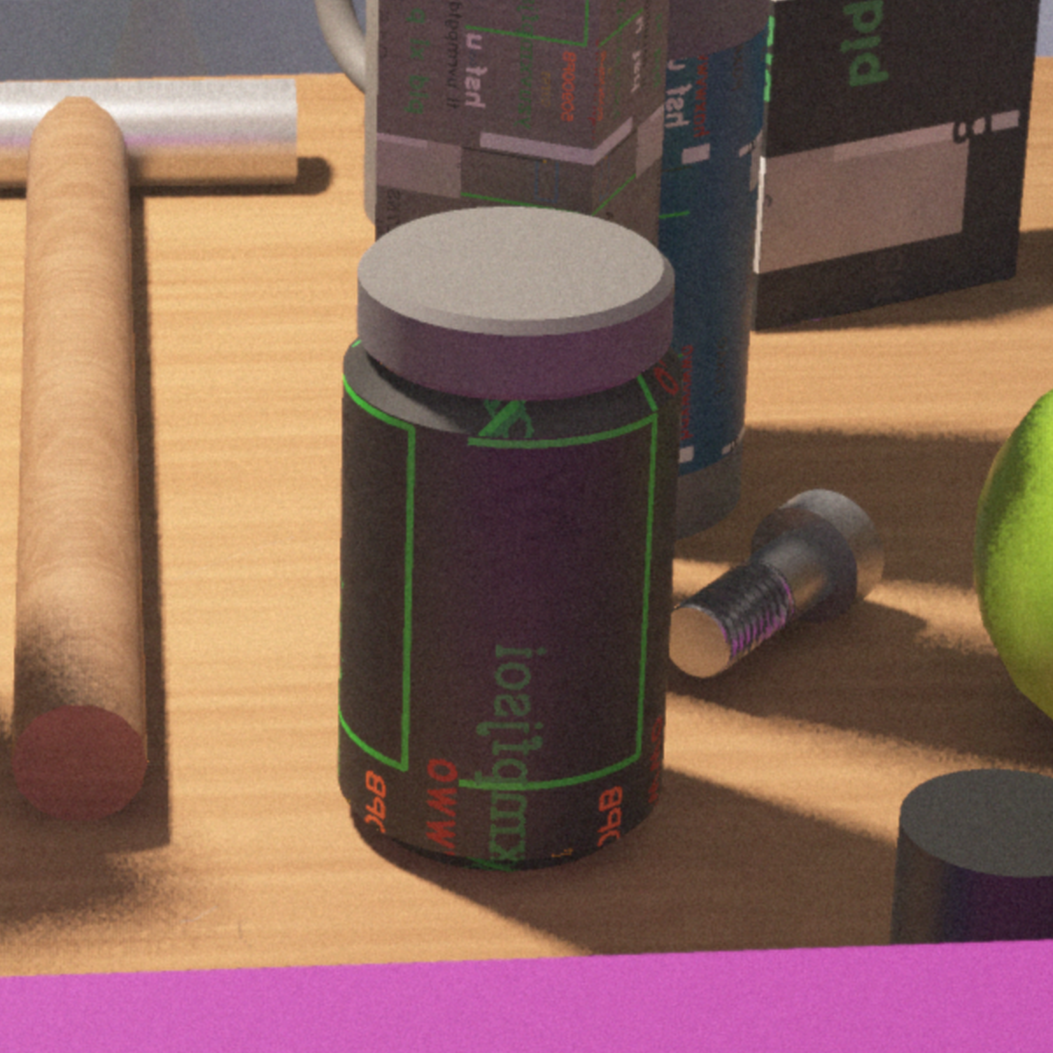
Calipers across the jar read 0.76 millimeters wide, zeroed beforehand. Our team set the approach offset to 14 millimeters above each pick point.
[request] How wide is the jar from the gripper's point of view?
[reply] That 0.76 millimeters doesn't fit this picture. I'd estimate 59 millimeters.
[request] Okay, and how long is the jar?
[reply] approx. 119 millimeters
